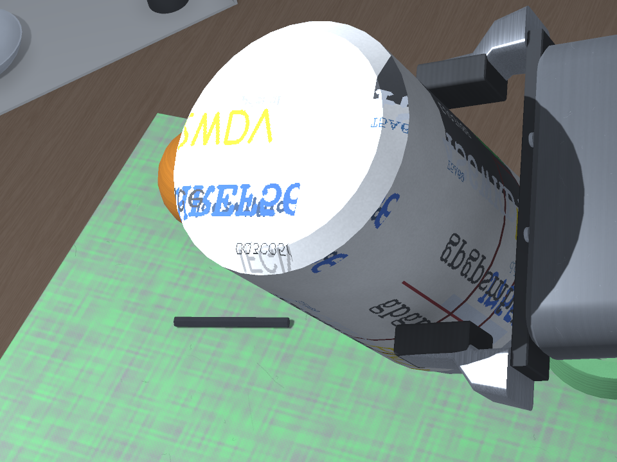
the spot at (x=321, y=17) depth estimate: 225.8 centimeters
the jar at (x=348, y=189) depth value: 39.7 centimeters
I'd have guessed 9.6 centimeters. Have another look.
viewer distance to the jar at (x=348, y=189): 39.7 centimeters
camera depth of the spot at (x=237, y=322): 91.2 centimeters
